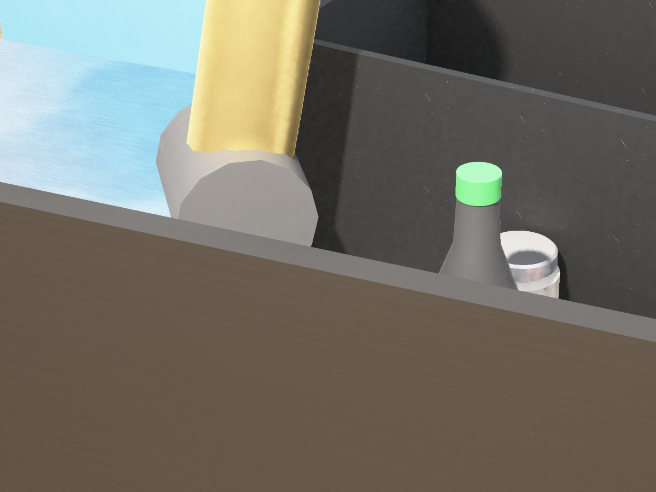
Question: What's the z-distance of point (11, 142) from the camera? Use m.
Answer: 1.712 m

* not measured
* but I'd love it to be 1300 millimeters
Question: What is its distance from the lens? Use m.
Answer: 1.712 m

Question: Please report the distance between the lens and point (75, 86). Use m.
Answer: 1.823 m

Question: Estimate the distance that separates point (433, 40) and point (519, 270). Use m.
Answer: 0.386 m

